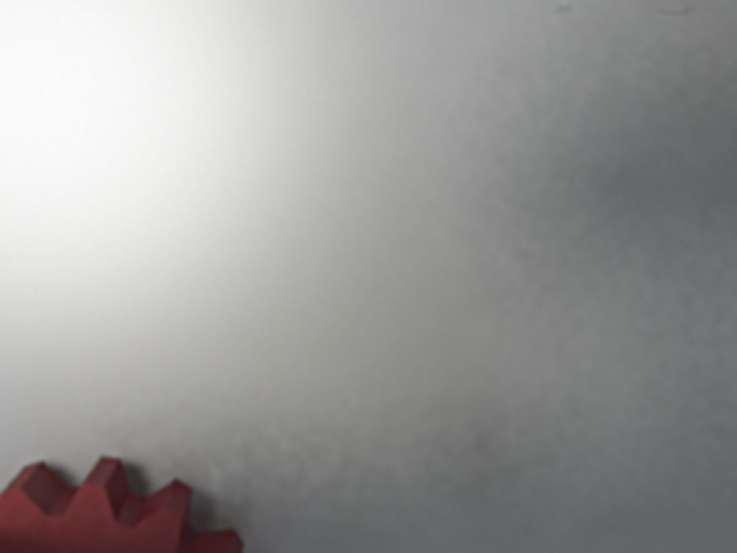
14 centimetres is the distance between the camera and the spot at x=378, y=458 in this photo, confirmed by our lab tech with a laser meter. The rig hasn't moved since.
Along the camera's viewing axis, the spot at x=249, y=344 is 14 centimetres out.
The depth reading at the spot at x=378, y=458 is 14 centimetres.
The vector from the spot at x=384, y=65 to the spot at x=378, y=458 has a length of 6 centimetres.
